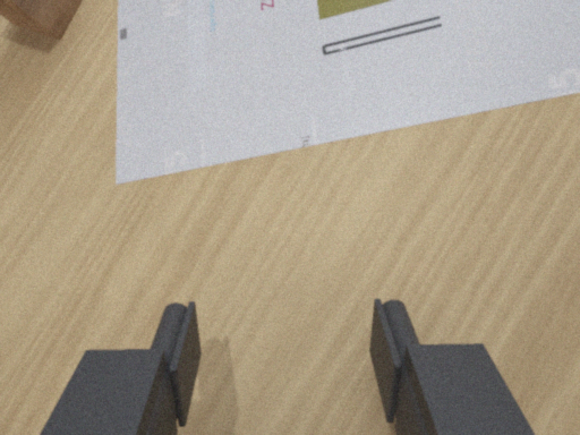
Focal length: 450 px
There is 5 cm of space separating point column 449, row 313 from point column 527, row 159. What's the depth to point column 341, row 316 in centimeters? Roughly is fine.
14 cm
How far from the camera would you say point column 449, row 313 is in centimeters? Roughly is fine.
13 cm
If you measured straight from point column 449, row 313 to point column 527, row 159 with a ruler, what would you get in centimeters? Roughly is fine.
5 cm
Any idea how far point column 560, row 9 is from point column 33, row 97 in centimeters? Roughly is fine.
20 cm
